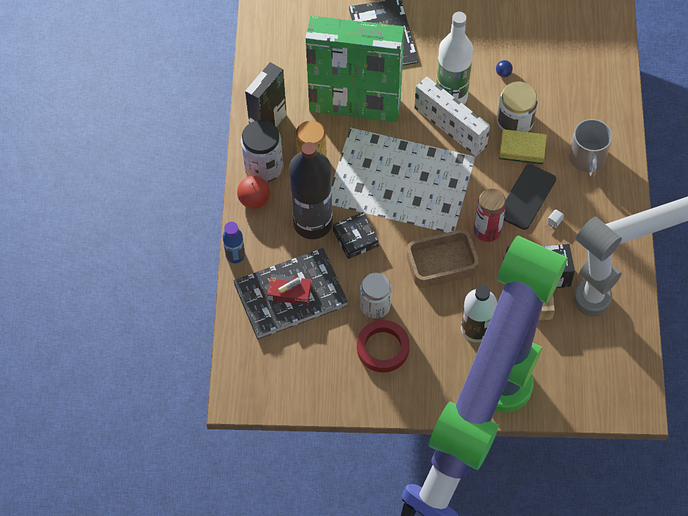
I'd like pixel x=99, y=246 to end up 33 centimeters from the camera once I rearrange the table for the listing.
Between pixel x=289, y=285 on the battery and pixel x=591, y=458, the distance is 106 centimeters.
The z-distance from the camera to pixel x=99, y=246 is 406 centimeters.
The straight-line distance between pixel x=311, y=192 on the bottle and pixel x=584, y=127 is 67 centimeters.
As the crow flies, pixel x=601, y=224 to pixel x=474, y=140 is 55 centimeters.
